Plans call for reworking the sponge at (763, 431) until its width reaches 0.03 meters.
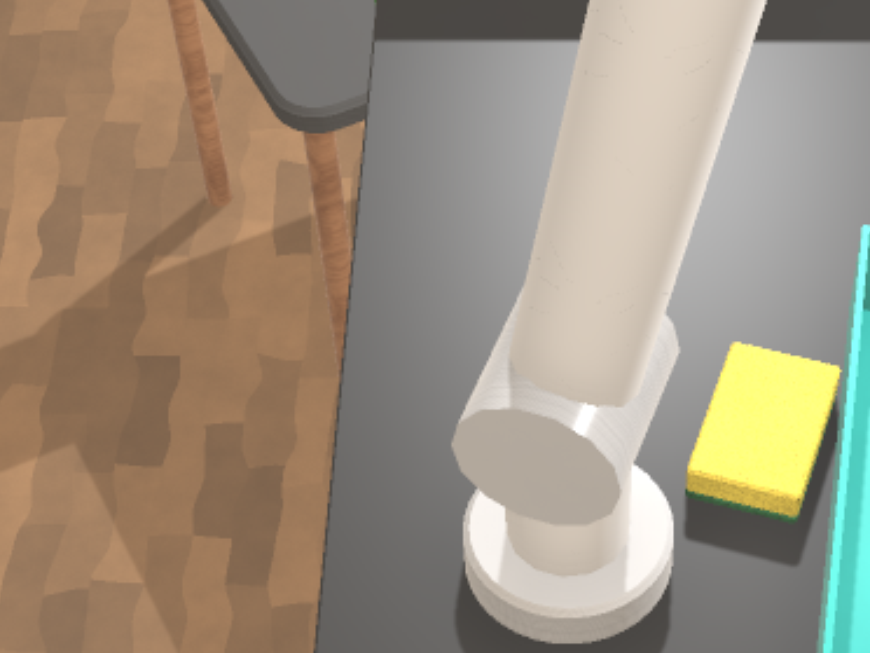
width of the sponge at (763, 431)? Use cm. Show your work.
Depth ≈ 124.9 cm
Opposite edges: (706, 414), (818, 449)
Apparent size = √((818 − 706)² + (449 − 414)²) = 117 px
Focal length ≈ 2090 px
True size = depth × apparent size / focal length = 124.9 × 117 / 2090 = 7.0 cm
